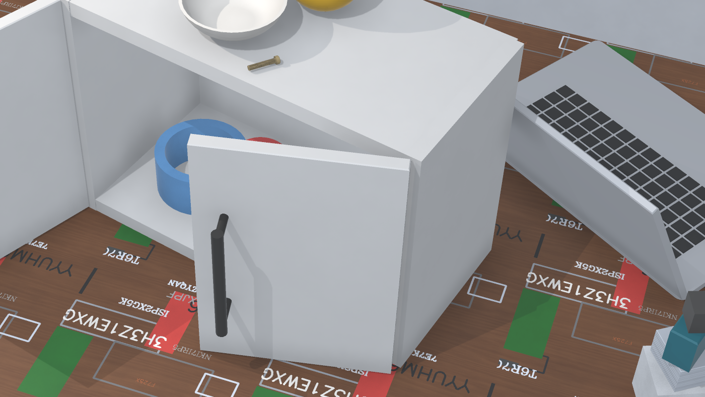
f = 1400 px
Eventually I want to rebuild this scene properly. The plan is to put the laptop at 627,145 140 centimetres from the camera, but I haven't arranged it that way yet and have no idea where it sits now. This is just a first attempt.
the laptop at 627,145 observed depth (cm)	156.9
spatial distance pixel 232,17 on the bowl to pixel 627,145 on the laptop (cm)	52.2
